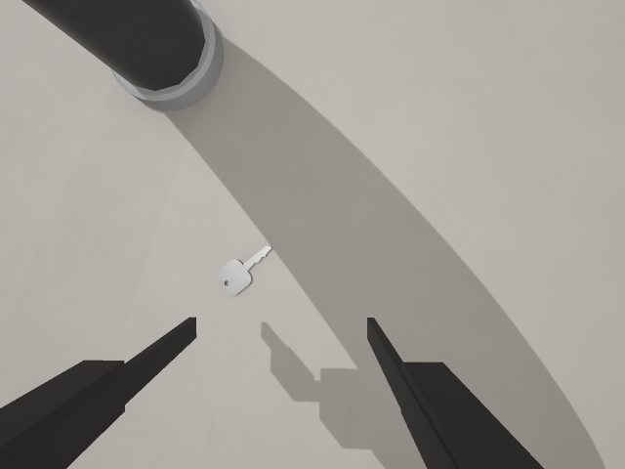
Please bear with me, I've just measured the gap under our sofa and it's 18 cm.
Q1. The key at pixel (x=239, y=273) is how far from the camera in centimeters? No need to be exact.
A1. Approximately 23 cm.

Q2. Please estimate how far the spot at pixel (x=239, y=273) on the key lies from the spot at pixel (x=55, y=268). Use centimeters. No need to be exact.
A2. It comes to 16 cm.

